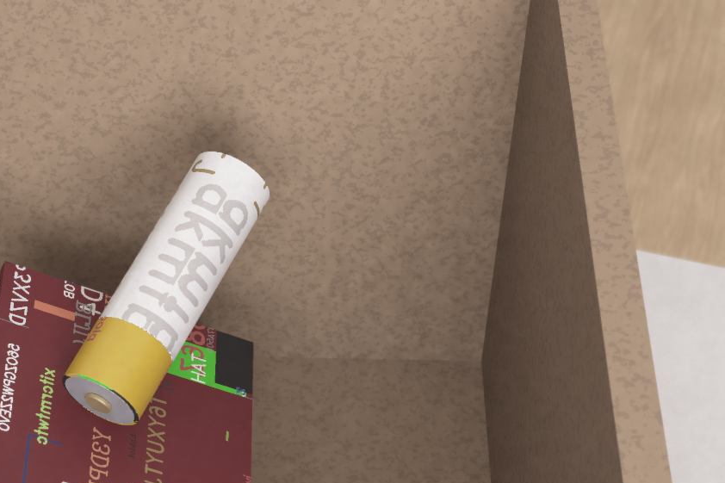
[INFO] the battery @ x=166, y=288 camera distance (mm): 507
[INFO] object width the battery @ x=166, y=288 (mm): 21
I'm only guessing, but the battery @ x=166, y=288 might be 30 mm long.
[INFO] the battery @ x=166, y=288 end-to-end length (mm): 73
